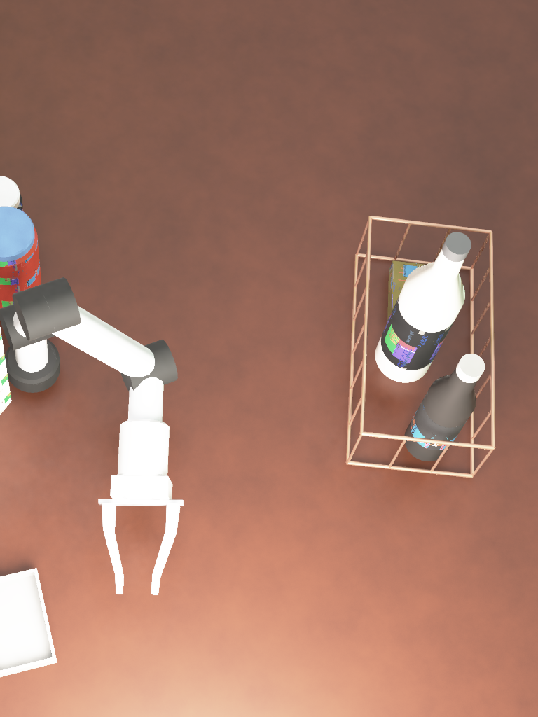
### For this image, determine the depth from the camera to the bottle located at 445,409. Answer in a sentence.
Its depth is about 1.54 m.

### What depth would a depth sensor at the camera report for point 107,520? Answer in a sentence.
The depth is 1.48 m.

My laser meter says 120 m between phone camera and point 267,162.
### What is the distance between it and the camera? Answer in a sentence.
About 1.84 m, going by the photo. Is 120 m a typo?

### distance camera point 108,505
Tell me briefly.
Depth: 1.48 m.

